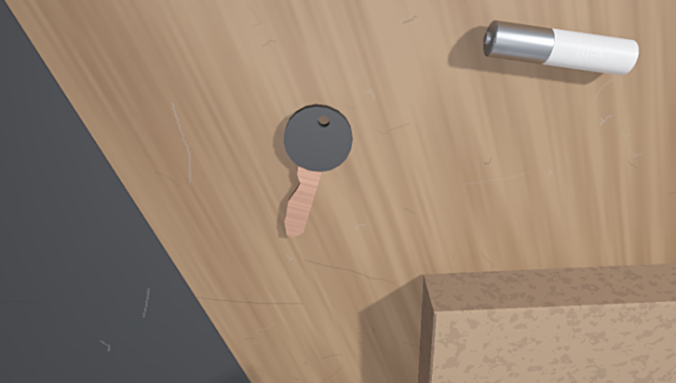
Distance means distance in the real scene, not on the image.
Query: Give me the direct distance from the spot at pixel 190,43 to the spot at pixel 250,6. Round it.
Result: 0.02 metres
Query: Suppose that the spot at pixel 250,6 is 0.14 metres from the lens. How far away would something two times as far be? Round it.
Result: 0.28 metres
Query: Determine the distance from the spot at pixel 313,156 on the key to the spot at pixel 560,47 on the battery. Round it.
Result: 0.08 metres
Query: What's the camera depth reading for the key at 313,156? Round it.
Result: 0.16 metres
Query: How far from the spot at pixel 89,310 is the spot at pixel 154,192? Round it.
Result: 0.07 metres
